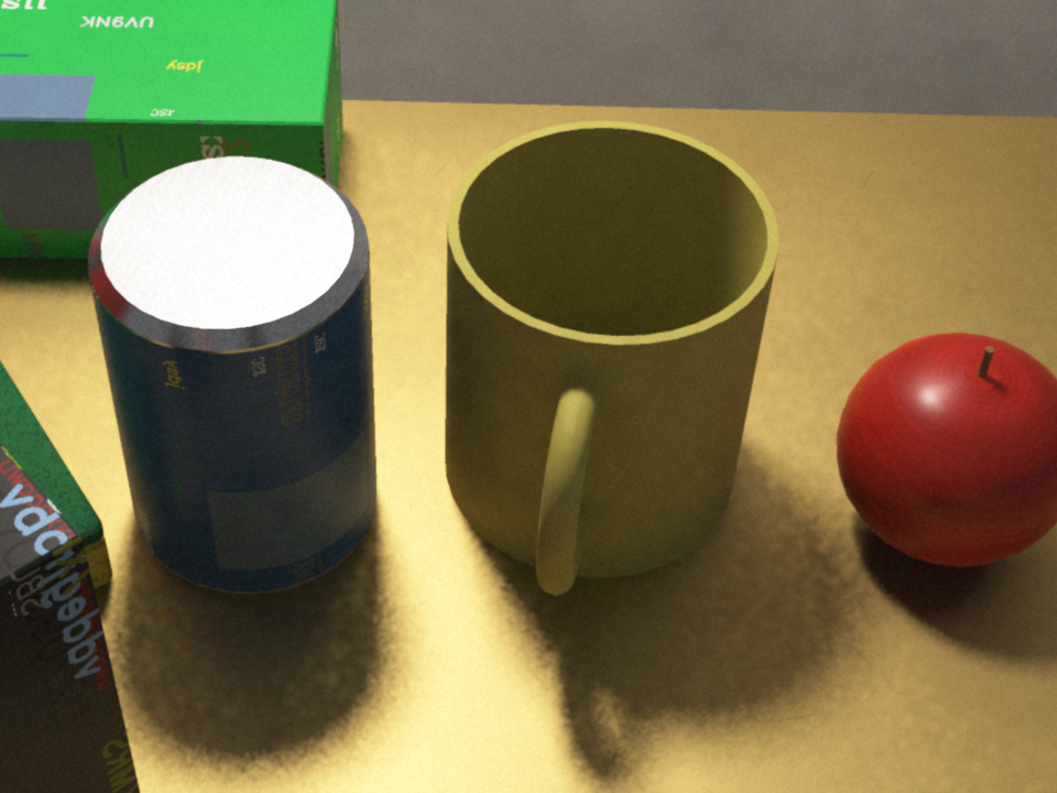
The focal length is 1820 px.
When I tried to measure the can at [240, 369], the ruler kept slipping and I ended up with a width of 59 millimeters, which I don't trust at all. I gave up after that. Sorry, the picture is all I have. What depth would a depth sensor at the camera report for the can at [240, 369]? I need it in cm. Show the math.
Actual size ~ 7.1 cm
Opposite edges: (109, 379), (372, 371)
Apparent size = sqrt((372 - 109)**2 + (379 - 371)**2) = 263 px
Depth = focal length * actual size / apparent size = 1820 * 7.1 / 263 = 49.1 cm
